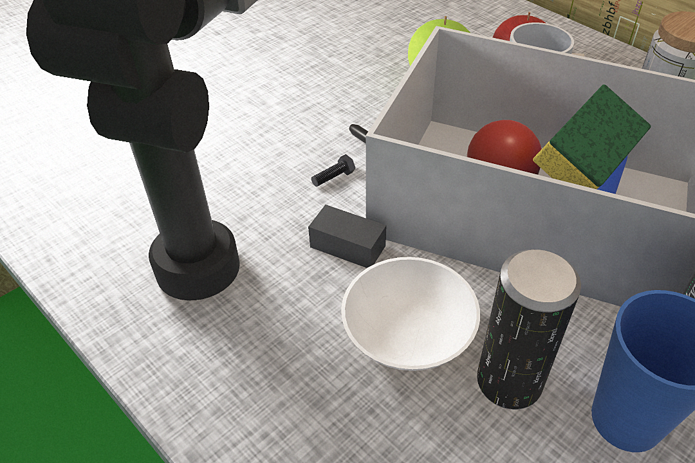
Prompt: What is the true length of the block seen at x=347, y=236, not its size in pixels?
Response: Around 7 cm.

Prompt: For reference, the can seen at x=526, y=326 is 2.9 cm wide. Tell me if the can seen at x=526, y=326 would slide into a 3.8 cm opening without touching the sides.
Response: Yes.

